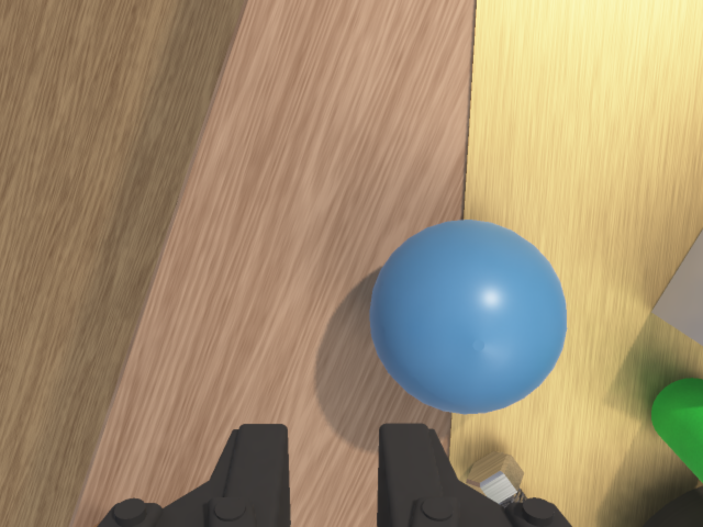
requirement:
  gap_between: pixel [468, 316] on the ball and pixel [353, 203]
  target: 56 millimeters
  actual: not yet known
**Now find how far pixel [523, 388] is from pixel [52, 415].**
roughly 1284 millimeters

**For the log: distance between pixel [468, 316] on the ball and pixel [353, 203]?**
roughly 82 millimeters

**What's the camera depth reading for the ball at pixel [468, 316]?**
roughly 200 millimeters

